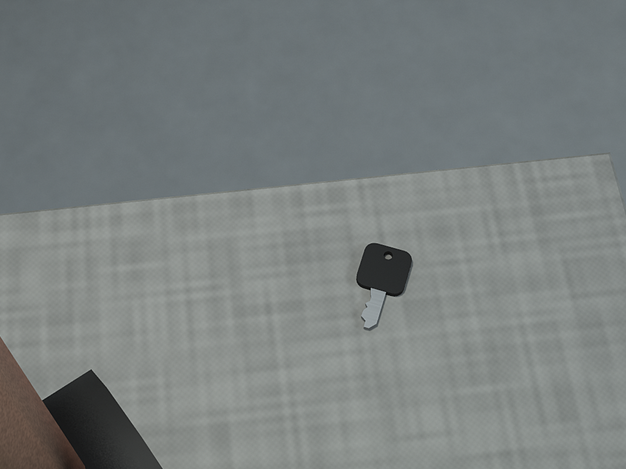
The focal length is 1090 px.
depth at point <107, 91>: 61 inches
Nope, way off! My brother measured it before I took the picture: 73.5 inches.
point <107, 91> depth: 73.5 inches
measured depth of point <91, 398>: 14 inches
